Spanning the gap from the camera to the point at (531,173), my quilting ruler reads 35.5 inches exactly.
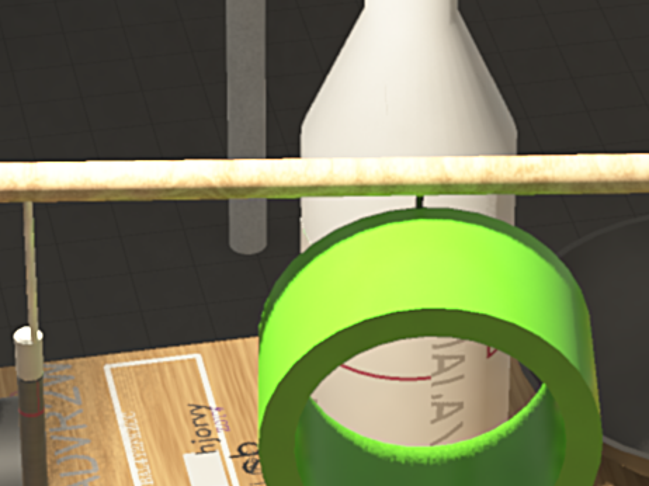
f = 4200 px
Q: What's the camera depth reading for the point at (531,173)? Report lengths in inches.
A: 35.5 inches
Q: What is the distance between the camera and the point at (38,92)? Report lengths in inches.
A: about 101.9 inches
